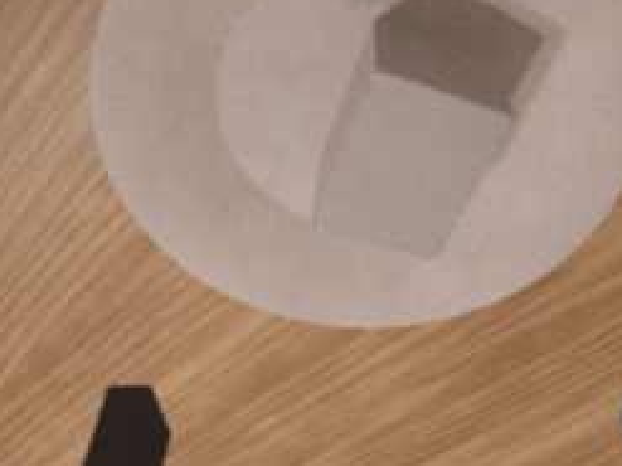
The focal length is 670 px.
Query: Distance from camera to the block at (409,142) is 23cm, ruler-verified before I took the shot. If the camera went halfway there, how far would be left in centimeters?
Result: 11.5
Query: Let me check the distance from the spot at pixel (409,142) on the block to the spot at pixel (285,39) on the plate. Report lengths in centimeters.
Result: 6.9
